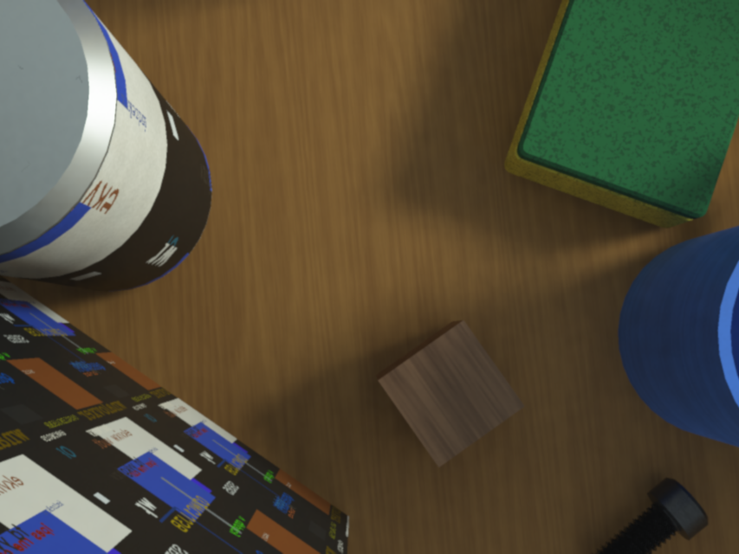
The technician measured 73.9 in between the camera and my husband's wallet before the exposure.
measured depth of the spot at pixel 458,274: 11.4 in
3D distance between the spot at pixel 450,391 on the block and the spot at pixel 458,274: 1.9 in
